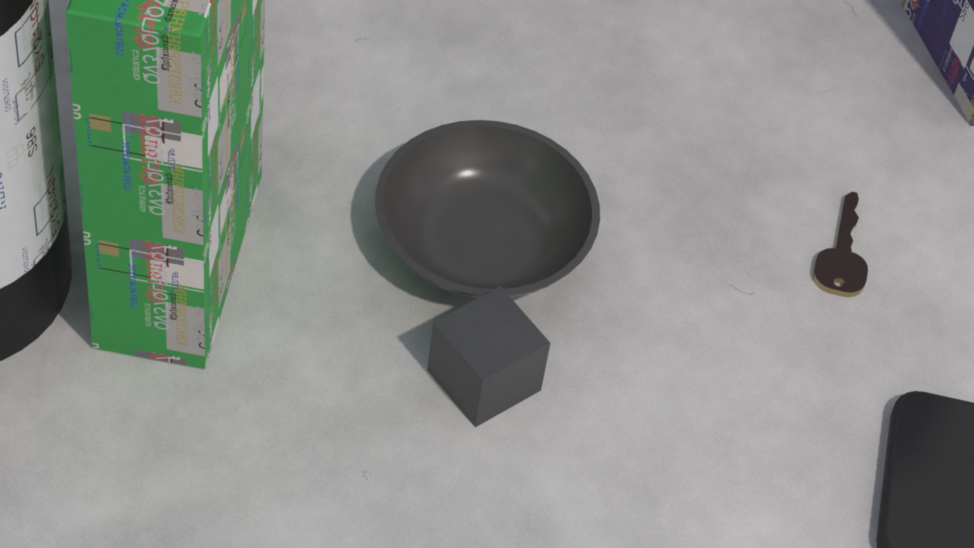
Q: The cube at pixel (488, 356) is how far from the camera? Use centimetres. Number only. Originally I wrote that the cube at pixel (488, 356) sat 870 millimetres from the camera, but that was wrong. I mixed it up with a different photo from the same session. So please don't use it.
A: 76.5
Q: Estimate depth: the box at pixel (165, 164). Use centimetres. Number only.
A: 70
